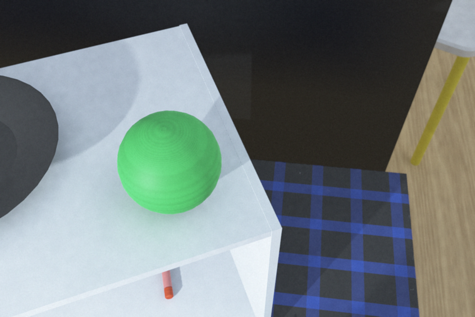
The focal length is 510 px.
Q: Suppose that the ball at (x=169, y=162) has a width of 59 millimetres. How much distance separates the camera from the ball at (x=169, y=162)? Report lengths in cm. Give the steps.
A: True span = 5.9 cm, as given
Edges: (117, 162), (221, 162)
Span in pixels = 221 - 117 = 104 px
Depth = focal length * true span / span in pixels = 510 * 5.9 / 104 = 28.9 cm
